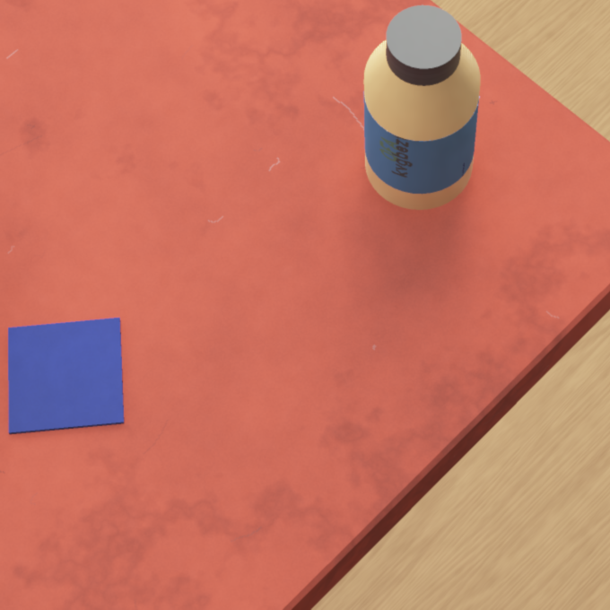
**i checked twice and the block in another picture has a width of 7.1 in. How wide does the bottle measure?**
approx. 1.8 in

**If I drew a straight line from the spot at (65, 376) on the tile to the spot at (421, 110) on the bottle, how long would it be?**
approx. 7.3 in

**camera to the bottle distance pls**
approx. 29 in

